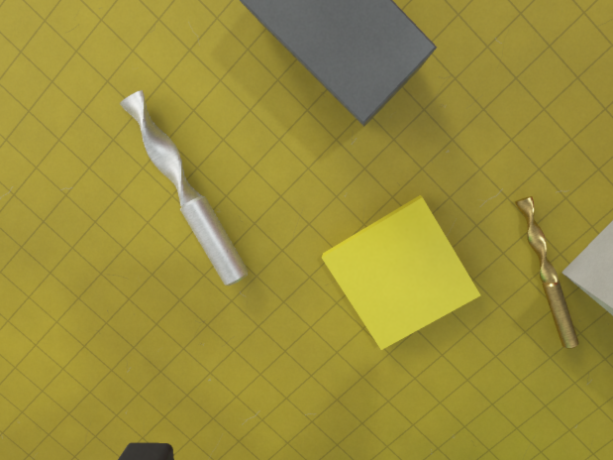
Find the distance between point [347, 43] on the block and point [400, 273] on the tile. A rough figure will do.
10 cm
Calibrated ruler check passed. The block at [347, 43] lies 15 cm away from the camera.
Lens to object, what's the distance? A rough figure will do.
15 cm
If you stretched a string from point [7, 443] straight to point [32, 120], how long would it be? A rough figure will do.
17 cm
